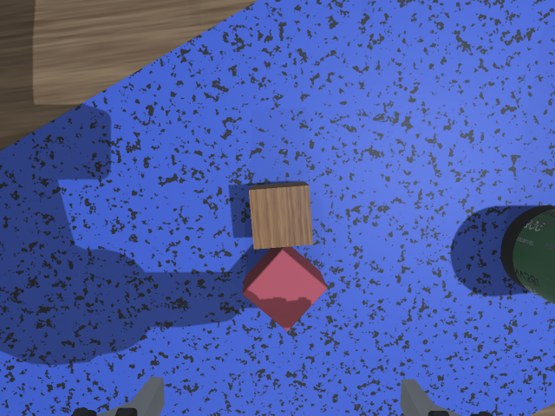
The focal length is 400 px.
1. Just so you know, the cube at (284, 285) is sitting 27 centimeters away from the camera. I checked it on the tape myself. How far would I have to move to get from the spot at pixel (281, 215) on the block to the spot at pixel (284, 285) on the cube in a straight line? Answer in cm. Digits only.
5
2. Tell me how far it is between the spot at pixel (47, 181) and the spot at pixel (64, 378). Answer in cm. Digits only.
16
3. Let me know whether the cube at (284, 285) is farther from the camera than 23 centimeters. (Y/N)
Y.
